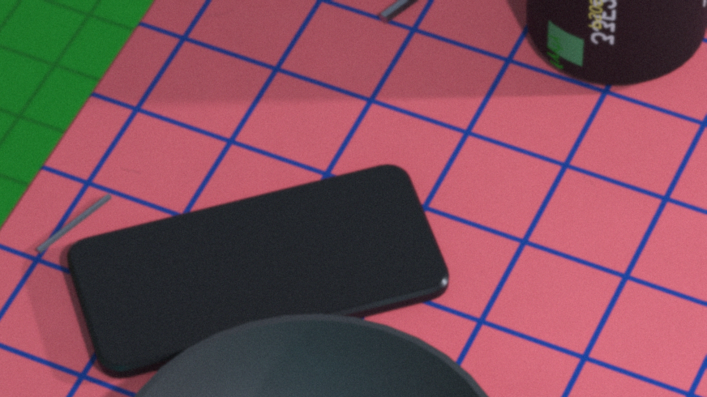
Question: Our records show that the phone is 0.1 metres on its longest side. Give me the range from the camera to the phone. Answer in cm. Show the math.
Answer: Actual size ~ 10.0 cm (as stated)
Edges: (83, 313), (429, 225)
Size in the image = sqrt((429 - 83)**2 + (313 - 225)**2) = 357 px
Focal length ~ 3000 px
Distance from the camera = focal length * actual size / size in the image = 3000 * 10.0 / 357 = 84.0 cm
